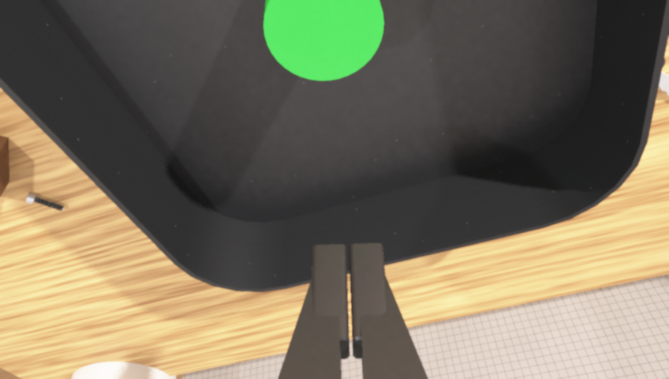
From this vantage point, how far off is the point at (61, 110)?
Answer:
0.186 m
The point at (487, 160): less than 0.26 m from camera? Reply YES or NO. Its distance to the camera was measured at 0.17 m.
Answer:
YES
